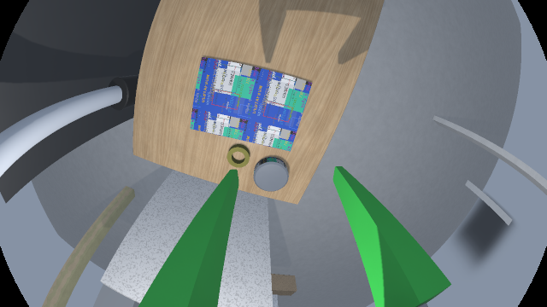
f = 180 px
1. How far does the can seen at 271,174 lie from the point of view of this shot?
~42.1 centimetres
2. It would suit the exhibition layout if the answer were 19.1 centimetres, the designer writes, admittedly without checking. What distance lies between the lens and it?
~42.1 centimetres
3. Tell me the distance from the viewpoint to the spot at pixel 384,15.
~78.1 centimetres
